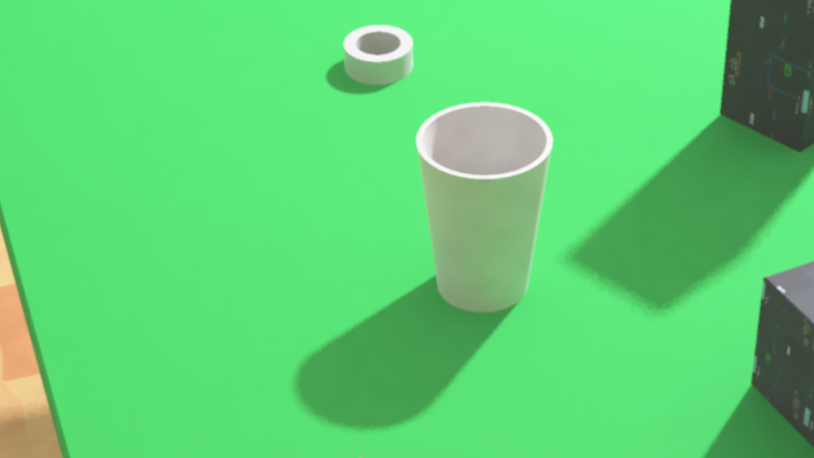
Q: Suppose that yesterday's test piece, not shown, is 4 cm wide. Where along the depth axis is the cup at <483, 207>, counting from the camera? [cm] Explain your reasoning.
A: True size ≈ 6.8 cm
Edges: (428, 215), (542, 198)
Size in the image = sqrt((542 - 428)^2 + (215 - 198)^2) = 115 px
Focal length ≈ 2210 px
Depth = focal length * true size / size in the image = 2210 * 6.8 / 115 = 130.7 cm
